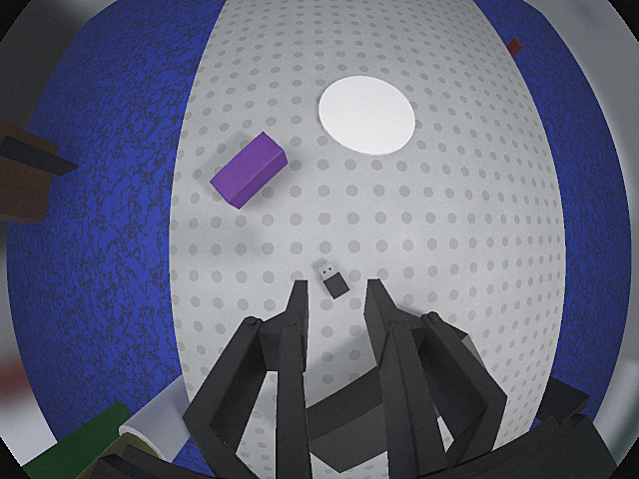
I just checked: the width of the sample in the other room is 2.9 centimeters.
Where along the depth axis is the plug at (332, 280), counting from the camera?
Roughly 18.8 centimeters.
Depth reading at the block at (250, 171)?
17.1 centimeters.
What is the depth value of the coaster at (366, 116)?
It's 20.2 centimeters away.
